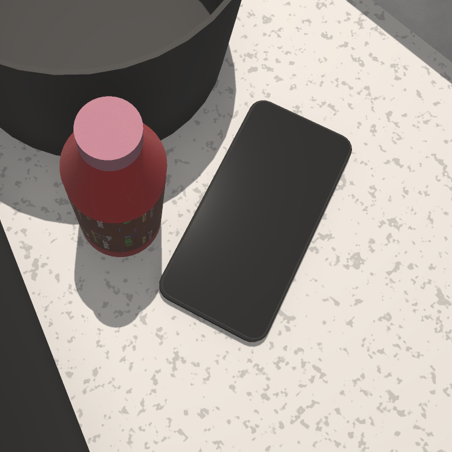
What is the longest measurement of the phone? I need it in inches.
6.1
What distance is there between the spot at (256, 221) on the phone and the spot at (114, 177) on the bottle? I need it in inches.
5.5
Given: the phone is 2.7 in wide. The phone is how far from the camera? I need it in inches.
13.3
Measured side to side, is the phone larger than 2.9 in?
No.
